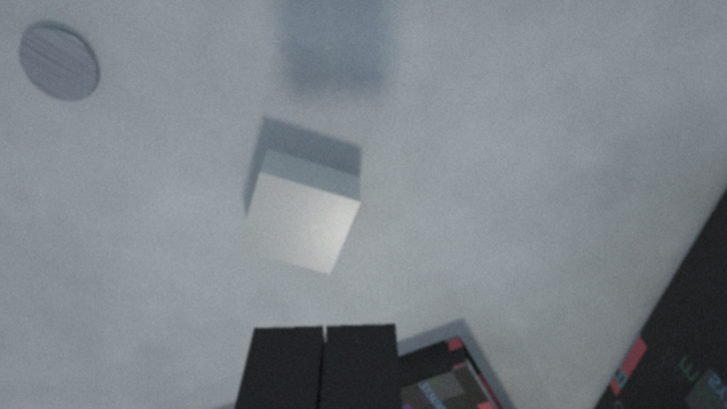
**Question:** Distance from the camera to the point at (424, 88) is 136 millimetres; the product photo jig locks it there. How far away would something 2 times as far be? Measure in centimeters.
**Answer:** It works out to 27.2cm.

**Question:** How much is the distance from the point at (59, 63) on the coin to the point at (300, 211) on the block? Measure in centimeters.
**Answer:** 7.5cm

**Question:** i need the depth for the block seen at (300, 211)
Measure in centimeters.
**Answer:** It's 14cm away.

